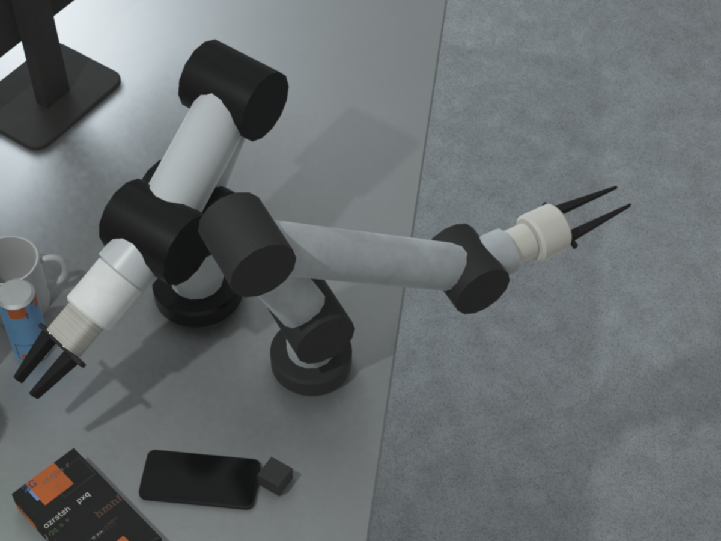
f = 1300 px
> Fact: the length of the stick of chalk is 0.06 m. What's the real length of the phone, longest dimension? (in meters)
0.15 m.
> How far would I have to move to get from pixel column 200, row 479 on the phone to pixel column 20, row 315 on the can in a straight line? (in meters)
0.33 m.
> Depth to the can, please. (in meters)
1.78 m.
